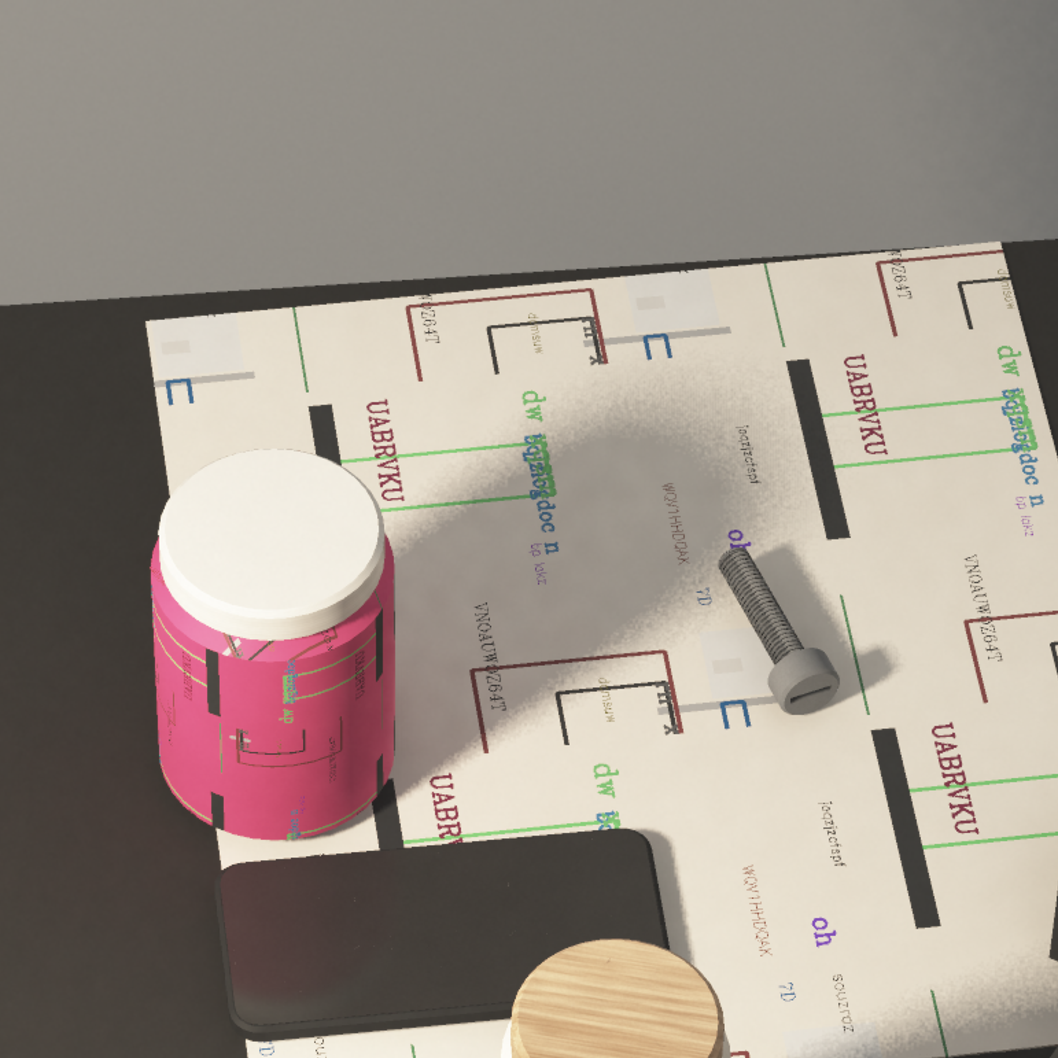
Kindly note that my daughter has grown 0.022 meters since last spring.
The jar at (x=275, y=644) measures 0.08 meters across.
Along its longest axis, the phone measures 0.15 meters.
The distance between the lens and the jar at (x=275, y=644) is 2.04 meters.
